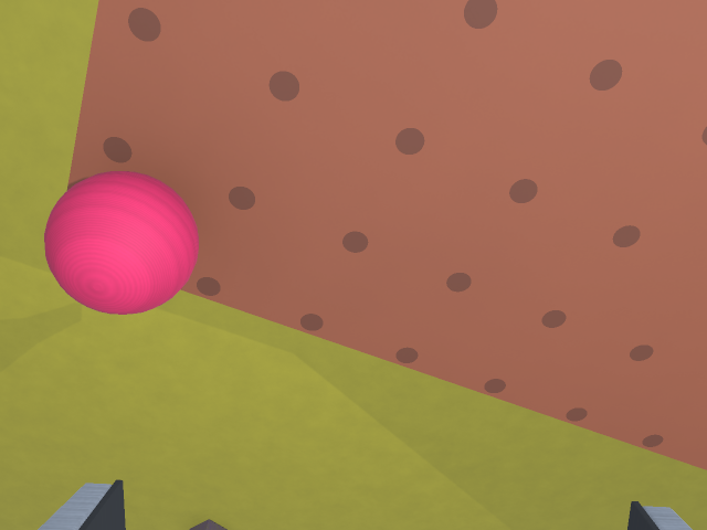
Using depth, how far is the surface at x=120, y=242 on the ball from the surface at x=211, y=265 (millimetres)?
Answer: The distance is about 53 mm.
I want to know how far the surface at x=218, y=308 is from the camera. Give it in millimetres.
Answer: The camera is 1244 mm from the surface at x=218, y=308.
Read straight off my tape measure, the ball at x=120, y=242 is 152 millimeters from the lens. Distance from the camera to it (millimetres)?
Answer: No need to estimate: it's 152 mm.
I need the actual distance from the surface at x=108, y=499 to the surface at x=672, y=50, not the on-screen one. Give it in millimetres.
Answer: I get 175 mm.
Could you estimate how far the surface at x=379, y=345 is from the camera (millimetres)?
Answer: The camera is 223 mm from the surface at x=379, y=345.
